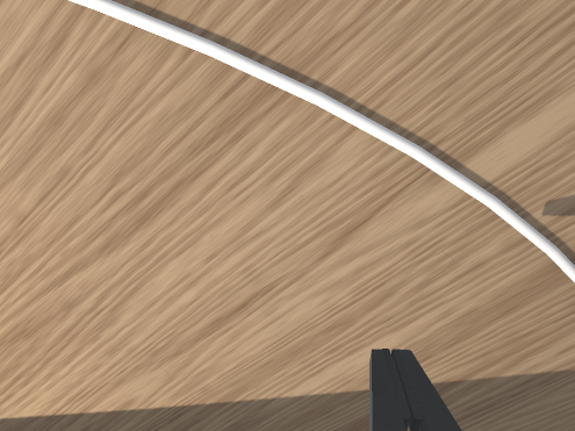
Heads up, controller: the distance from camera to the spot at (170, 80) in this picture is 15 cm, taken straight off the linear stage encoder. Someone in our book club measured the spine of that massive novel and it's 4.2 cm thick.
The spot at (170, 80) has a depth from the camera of 15 cm.
